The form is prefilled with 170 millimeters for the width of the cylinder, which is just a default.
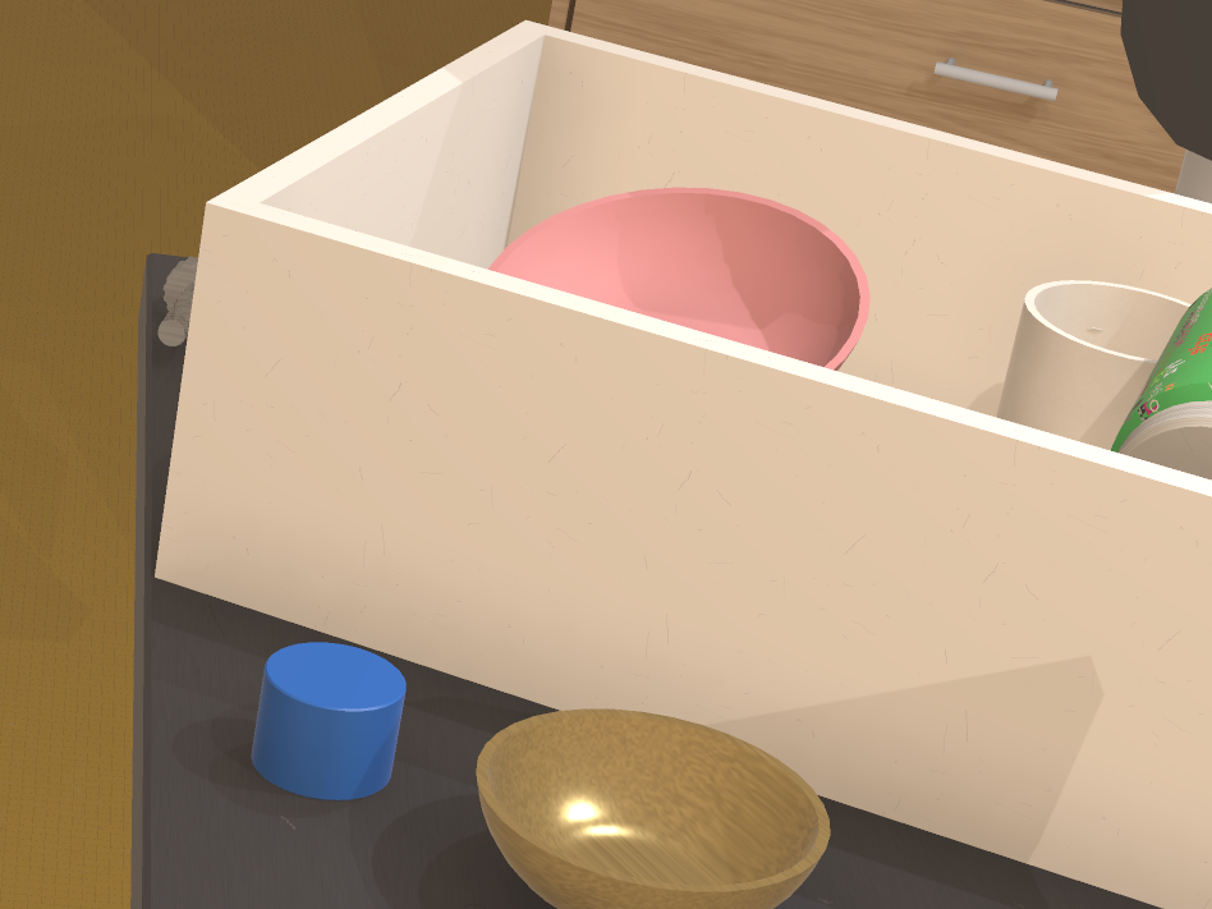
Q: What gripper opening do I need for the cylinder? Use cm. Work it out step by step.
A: Depth ≈ 90.1 cm
Edge pixels: (258, 710), (397, 733)
Span in the image = √((397 - 258)² + (733 - 710)²) = 141 px
Focal length ≈ 3360 px
True span = depth · span in the image / focal length = 90.1 · 141 / 3360 = 3.8 cm
